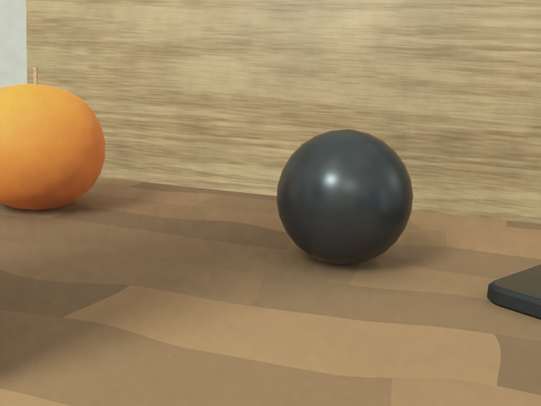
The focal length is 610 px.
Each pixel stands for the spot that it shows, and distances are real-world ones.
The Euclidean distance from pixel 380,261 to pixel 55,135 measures 8 inches.
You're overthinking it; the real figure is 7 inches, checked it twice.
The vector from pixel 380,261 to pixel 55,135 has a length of 7 inches.
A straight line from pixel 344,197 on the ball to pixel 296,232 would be 1 inch long.
